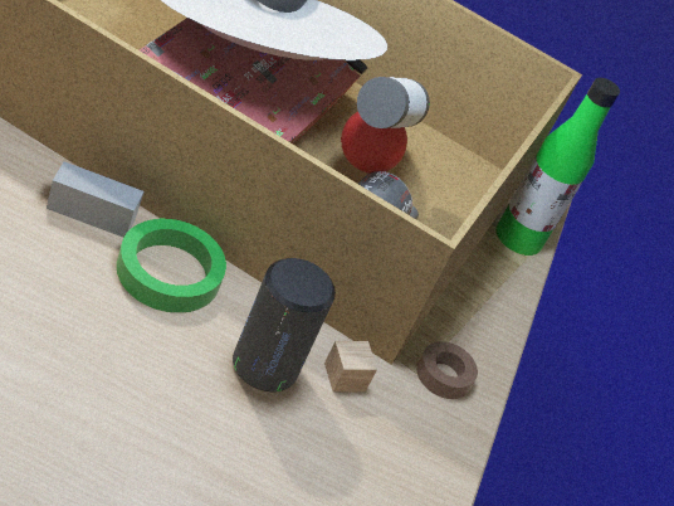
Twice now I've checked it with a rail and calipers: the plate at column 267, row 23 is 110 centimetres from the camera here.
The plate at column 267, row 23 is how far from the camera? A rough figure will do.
110 centimetres
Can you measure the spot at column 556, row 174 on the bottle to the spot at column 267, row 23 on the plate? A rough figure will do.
approx. 29 centimetres
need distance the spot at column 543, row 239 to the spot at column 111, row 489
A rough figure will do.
approx. 49 centimetres
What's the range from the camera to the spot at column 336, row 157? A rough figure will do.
approx. 115 centimetres
